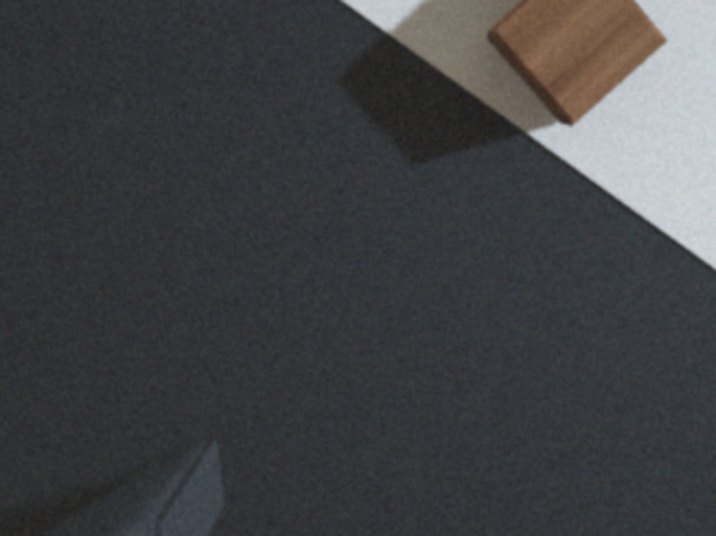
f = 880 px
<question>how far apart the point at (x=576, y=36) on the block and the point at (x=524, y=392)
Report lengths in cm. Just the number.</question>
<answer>11.4</answer>
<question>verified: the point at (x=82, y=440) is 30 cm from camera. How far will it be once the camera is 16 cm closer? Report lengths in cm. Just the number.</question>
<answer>14</answer>
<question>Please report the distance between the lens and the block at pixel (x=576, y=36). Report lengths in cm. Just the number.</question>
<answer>22.3</answer>
